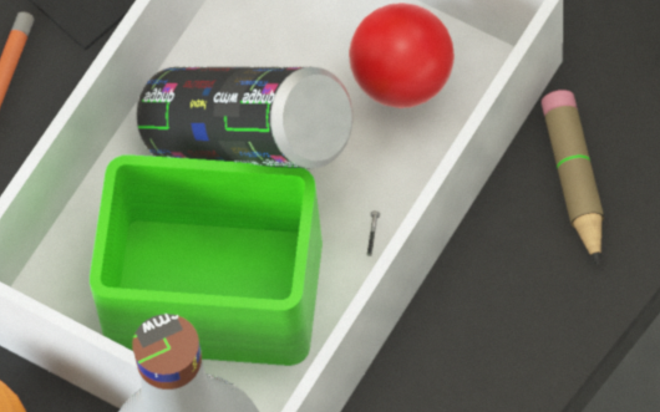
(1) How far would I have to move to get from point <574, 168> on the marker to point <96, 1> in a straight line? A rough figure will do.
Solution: 0.3 meters.
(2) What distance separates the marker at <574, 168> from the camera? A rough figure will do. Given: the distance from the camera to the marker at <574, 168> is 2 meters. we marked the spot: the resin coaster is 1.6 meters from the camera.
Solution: 2 meters.
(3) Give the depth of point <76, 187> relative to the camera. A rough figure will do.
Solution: 2 meters.
